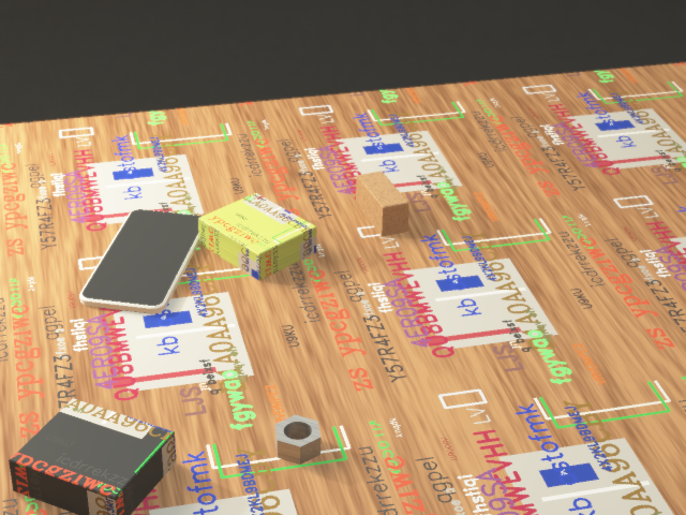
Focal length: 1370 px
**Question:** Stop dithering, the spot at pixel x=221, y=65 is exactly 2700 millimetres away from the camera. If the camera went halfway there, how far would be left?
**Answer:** 1350 millimetres

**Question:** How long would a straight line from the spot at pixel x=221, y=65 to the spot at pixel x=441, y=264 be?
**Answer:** about 1795 millimetres

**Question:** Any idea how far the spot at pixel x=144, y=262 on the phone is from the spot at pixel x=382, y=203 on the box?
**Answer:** about 177 millimetres

